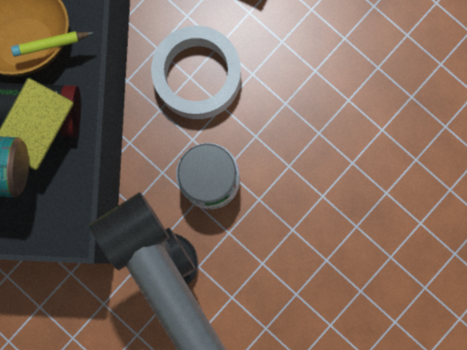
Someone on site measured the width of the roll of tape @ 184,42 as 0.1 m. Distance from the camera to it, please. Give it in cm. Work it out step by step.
True span ≈ 10.0 cm (from the question)
Endpoints: (157, 91), (236, 52)
Apparent span = sqrt((236 - 157)^2 + (91 - 52)^2) = 88 px
Focal length ≈ 1050 px
Distance = focal length * true span / apparent span = 1050 * 10.0 / 88 = 119.3 cm
